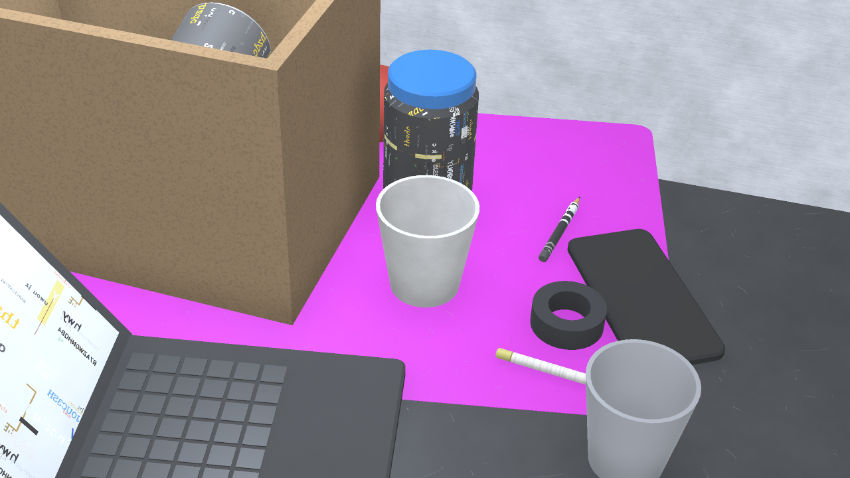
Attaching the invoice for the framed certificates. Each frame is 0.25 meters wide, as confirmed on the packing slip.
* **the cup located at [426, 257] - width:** 0.07 meters
